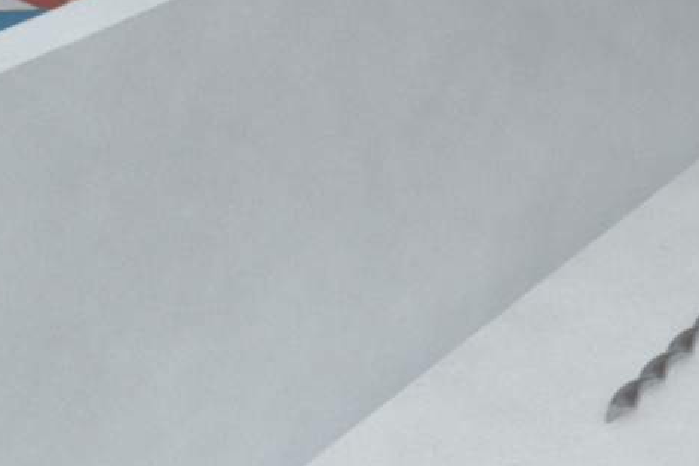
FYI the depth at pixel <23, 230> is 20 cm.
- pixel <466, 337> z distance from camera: 29 cm
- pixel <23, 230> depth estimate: 20 cm
